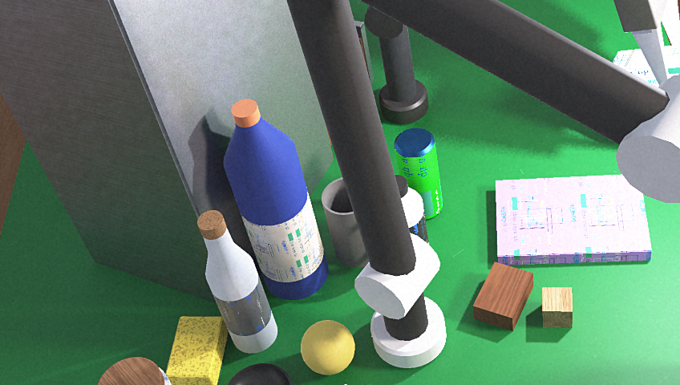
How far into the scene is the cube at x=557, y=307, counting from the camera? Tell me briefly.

I'd say 1227 mm.

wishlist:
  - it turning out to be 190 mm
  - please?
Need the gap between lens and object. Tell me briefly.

About 1227 mm from the camera.

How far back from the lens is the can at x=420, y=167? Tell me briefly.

1316 mm, roughly.

